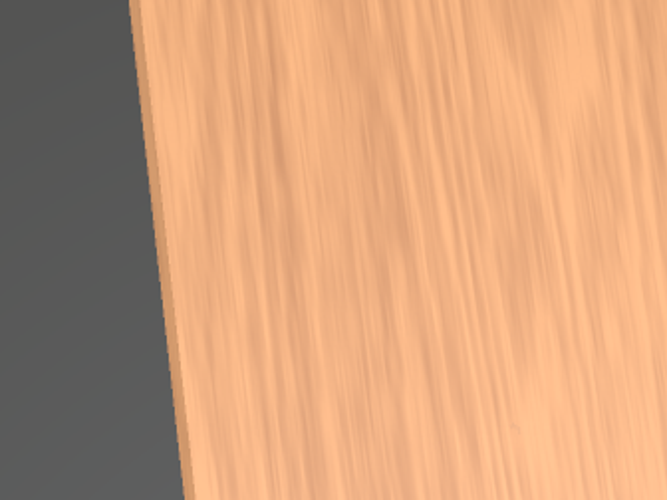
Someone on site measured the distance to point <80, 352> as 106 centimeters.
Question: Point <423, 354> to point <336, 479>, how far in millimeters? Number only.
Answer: 29

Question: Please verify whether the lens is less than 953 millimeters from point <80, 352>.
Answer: no

